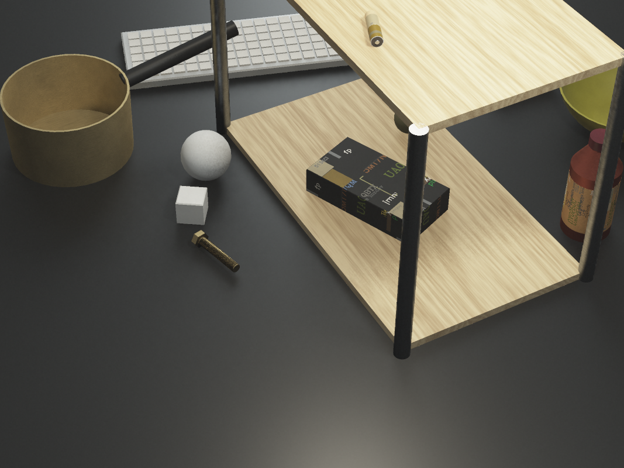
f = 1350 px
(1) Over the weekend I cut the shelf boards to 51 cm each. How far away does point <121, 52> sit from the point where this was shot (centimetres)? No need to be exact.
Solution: 200 cm
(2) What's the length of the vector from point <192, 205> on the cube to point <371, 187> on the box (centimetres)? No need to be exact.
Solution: 23 cm
